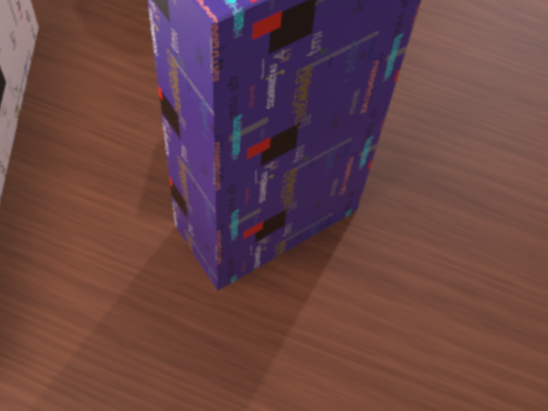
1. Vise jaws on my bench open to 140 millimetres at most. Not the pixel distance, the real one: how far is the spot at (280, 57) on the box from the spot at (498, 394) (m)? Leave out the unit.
0.208
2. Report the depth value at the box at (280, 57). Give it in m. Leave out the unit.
0.255
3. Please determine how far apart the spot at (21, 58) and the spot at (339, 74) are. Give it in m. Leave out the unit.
0.216
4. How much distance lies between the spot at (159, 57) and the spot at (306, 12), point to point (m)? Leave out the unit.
0.064
